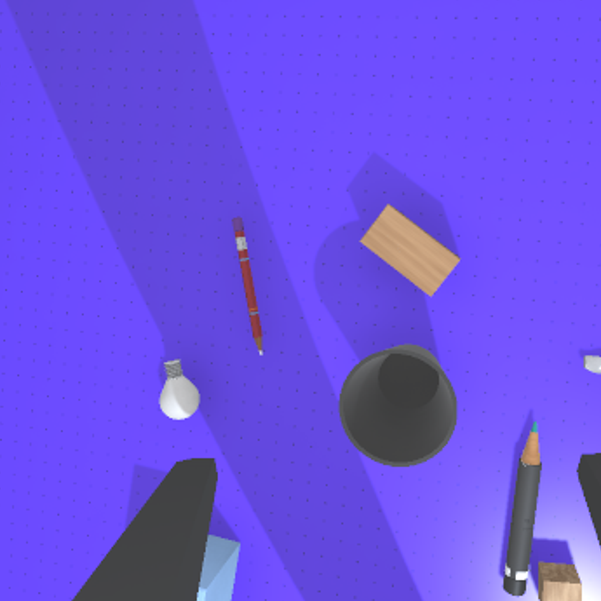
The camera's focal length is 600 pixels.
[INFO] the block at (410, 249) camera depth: 42.1 cm
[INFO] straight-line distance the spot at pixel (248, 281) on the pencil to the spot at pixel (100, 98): 20.4 cm
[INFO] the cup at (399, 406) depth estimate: 47.4 cm
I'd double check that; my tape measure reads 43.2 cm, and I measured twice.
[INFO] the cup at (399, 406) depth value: 43.2 cm
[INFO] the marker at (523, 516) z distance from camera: 40.5 cm
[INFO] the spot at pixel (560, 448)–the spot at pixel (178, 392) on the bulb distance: 27.5 cm
